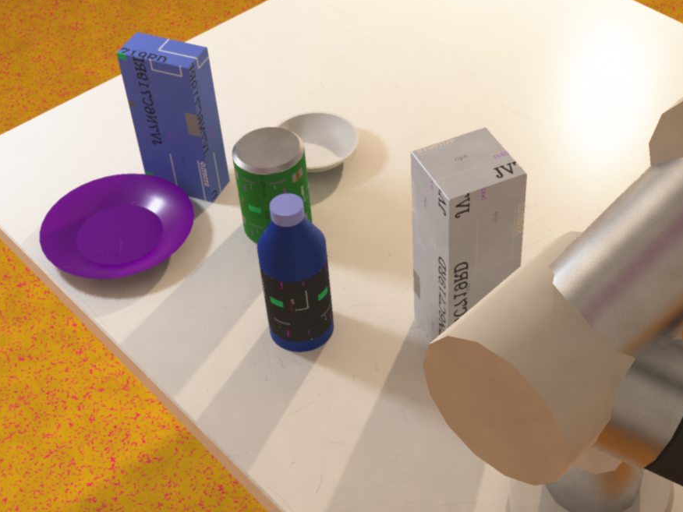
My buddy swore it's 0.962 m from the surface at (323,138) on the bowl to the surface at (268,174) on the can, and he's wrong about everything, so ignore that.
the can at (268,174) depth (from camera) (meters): 1.147
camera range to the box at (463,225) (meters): 0.968
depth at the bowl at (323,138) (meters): 1.343
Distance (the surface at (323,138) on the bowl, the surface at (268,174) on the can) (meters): 0.211
